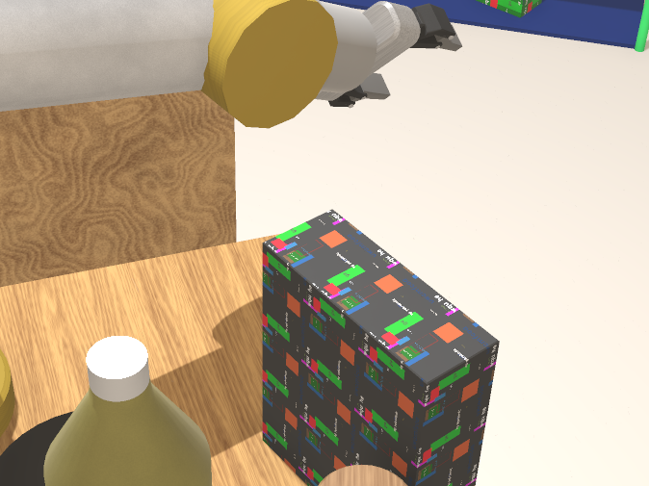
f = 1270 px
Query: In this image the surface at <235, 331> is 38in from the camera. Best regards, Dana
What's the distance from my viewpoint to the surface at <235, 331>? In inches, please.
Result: 38in.
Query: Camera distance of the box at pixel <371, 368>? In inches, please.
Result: 28.4in.
